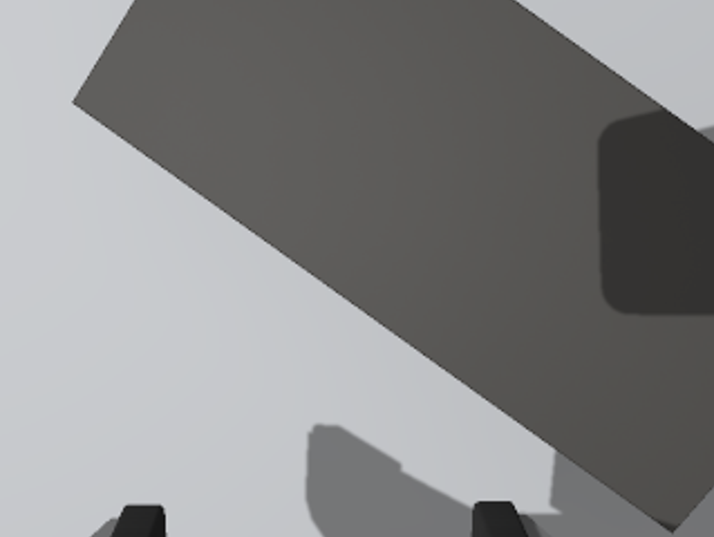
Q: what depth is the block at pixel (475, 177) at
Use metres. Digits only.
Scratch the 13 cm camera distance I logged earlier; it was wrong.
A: 0.138
